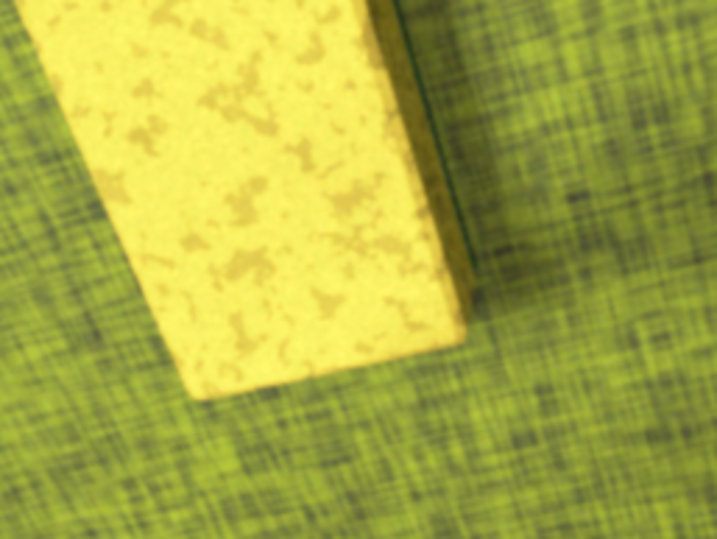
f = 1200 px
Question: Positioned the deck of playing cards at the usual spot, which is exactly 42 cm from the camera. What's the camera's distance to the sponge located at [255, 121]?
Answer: 21.9 cm

